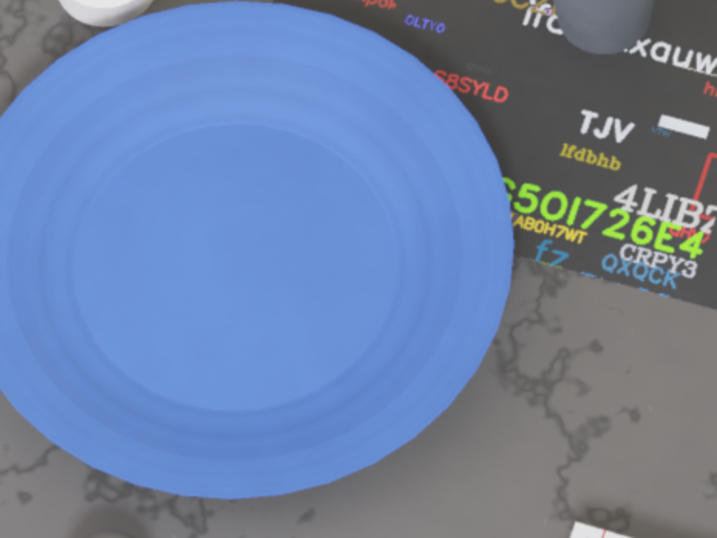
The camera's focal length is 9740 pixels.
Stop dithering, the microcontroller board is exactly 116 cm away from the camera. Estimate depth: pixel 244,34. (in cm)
About 472 cm.
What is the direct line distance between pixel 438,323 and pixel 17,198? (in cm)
About 21 cm.
